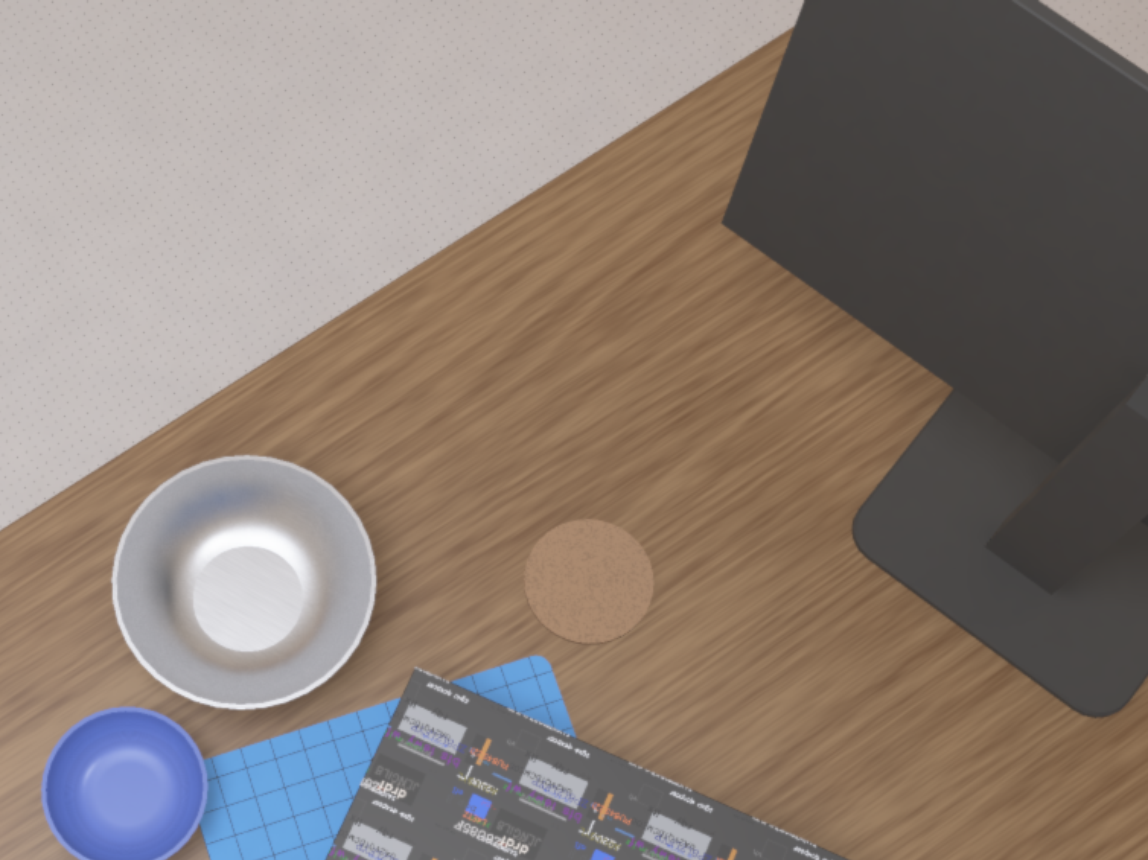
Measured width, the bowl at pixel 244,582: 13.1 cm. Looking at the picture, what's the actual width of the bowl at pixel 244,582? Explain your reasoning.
Actual size ~ 13.1 cm (as stated)
No estimate is needed, so the answer is 13.1 cm.
